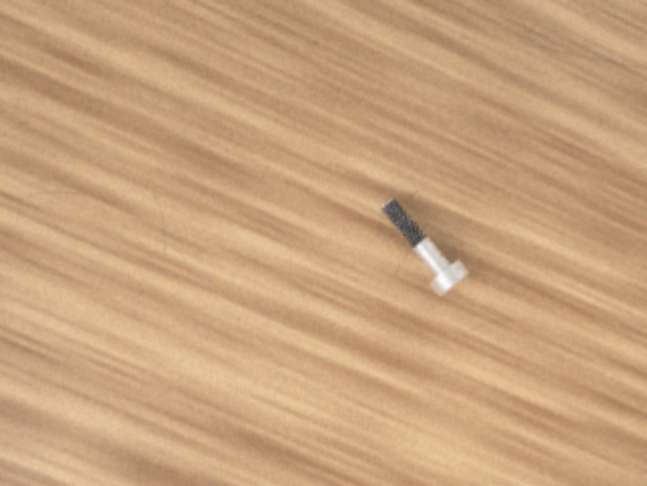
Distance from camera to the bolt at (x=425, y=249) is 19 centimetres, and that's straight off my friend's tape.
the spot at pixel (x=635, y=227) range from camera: 20 centimetres
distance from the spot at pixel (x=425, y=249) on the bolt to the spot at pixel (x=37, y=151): 11 centimetres
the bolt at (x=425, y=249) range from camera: 19 centimetres
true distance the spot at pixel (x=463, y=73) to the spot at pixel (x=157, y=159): 9 centimetres
